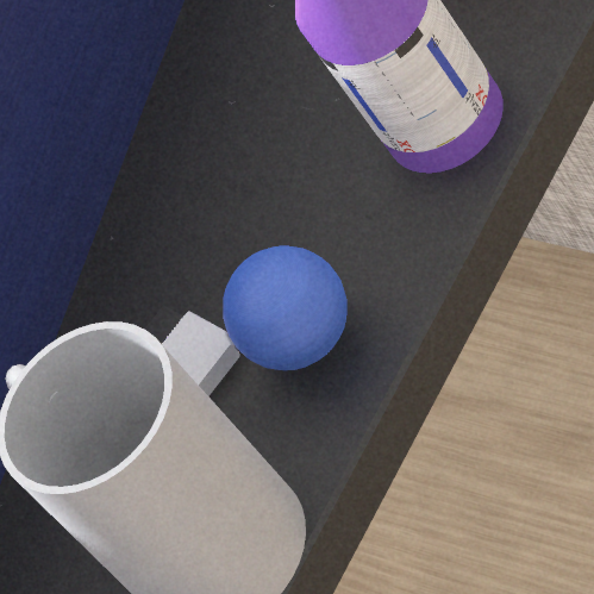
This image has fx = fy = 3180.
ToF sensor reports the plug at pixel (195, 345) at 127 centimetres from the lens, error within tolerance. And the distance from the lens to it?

127 centimetres.

